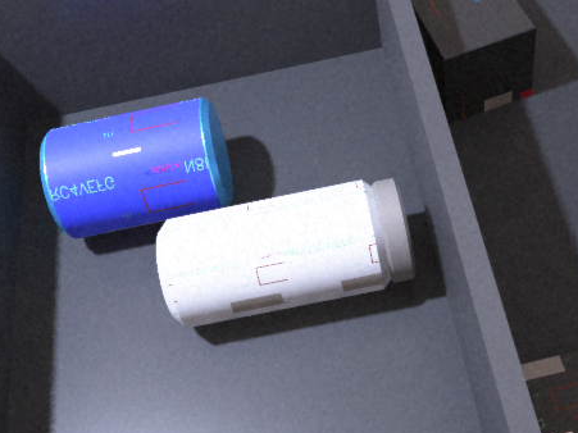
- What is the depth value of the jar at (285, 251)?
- Approx. 500 mm.
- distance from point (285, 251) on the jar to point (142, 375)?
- Approx. 123 mm.
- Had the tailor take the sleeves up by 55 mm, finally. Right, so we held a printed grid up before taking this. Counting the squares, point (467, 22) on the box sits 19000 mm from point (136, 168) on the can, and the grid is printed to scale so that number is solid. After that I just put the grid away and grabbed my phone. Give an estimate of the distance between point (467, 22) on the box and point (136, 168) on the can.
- About 232 mm, going by the photo. Is 19000 mm a typo?
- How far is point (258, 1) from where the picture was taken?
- Approx. 609 mm.
